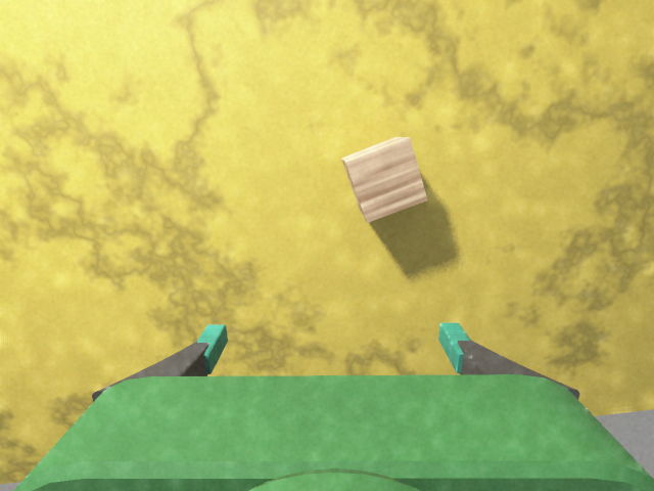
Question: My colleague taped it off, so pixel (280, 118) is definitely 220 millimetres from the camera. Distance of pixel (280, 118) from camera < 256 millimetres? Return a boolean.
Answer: True

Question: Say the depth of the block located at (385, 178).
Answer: 195 millimetres.

